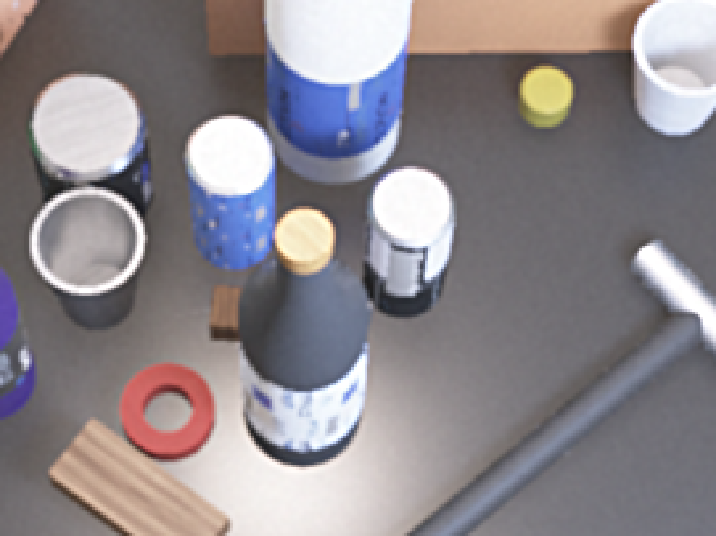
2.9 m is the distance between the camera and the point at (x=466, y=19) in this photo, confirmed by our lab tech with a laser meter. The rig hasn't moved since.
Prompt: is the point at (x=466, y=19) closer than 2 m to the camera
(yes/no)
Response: No

